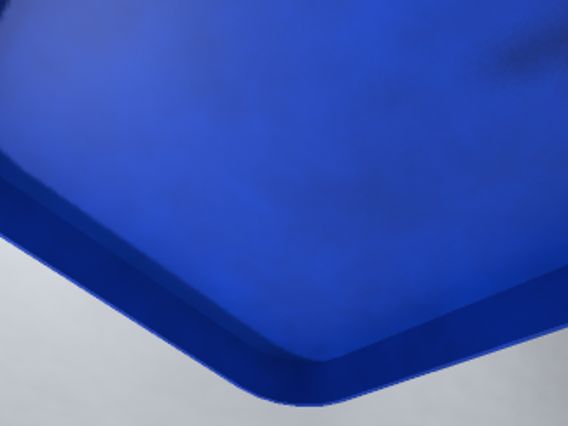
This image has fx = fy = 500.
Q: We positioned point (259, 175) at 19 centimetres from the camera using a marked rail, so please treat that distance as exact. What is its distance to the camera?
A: 19 centimetres.
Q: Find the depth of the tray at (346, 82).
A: It's 16.2 centimetres away.
